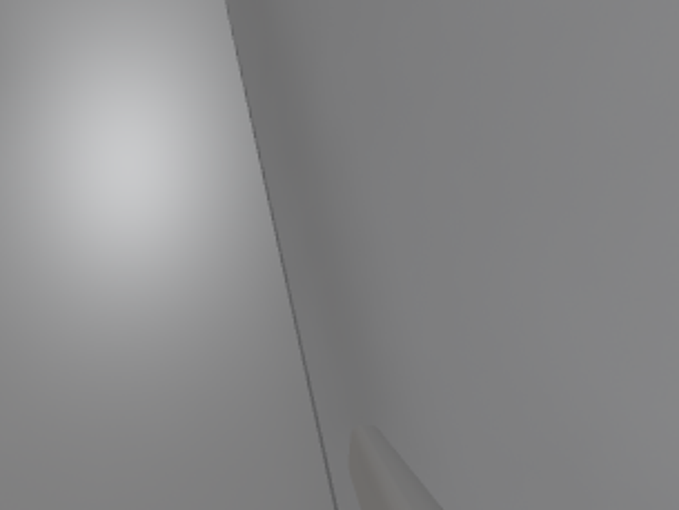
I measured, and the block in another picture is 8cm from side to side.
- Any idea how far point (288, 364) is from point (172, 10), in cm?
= 18.3
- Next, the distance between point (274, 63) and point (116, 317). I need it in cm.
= 16.6
